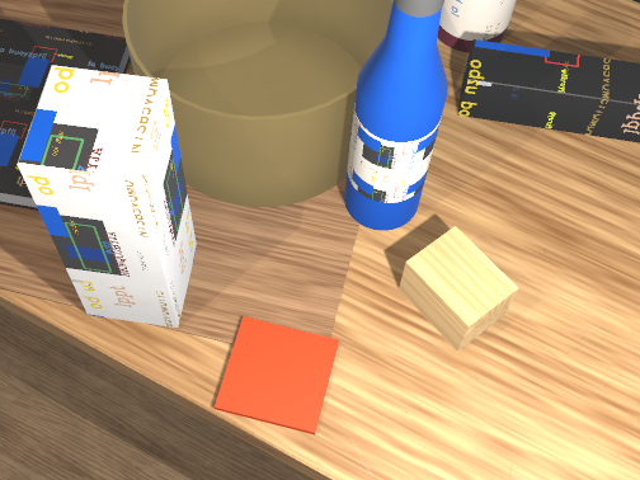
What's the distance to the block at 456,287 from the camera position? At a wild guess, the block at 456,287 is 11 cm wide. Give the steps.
Actual size: about 7.3 cm
Endpoints: (422, 250), (492, 324)
Size in the image = sqrt((492 - 422)^2 + (324 - 250)^2) = 102 px
Focal length: about 880 px
Depth = focal length * actual size / size in the image = 880 * 7.3 / 102 = 63.0 cm
